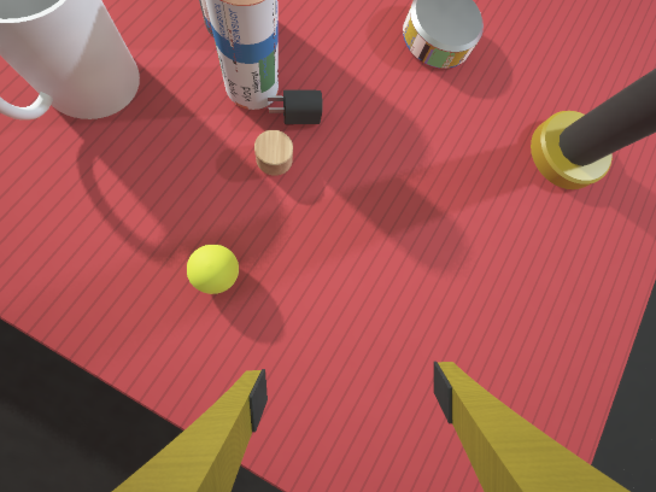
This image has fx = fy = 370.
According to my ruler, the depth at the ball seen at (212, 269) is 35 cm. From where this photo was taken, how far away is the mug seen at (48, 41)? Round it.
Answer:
31 cm
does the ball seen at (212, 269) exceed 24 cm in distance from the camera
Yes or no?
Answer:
yes
